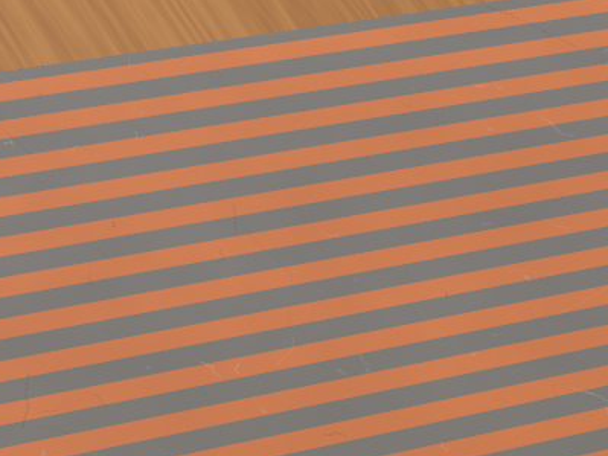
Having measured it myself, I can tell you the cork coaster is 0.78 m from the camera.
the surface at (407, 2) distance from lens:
2.63 m
